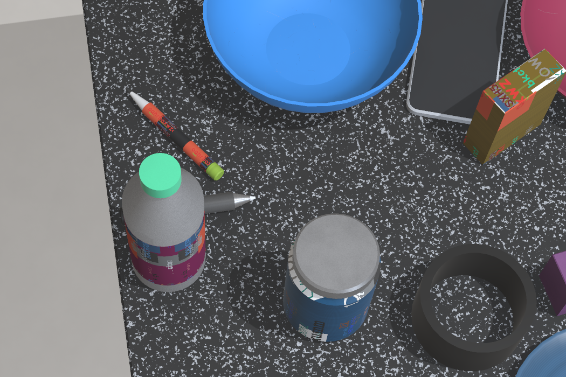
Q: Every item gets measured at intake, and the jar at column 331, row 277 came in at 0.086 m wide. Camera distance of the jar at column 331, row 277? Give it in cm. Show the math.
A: True span = 8.6 cm, as given
Edge pixels: (287, 265), (374, 289)
Span in the image = √((374 - 287)² + (289 - 265)²) = 90 px
Focal length ≈ 1230 px
Distance from the camera = focal length × true span / span in the image = 1230 × 8.6 / 90 = 117.5 cm
